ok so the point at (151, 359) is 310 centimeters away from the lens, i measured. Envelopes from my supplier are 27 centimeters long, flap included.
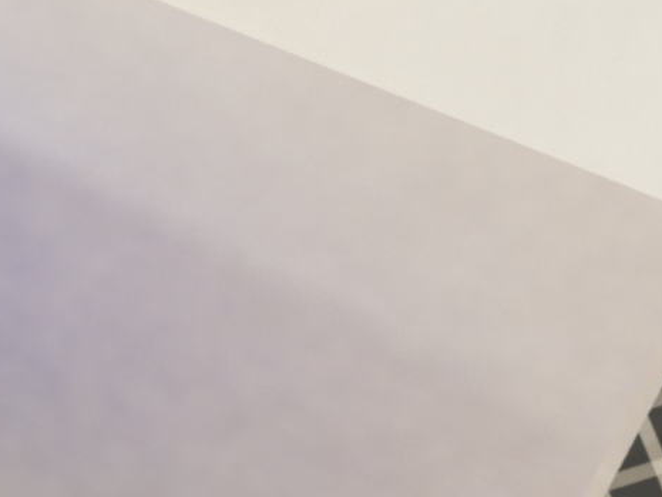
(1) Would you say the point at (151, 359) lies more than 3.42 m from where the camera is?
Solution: no
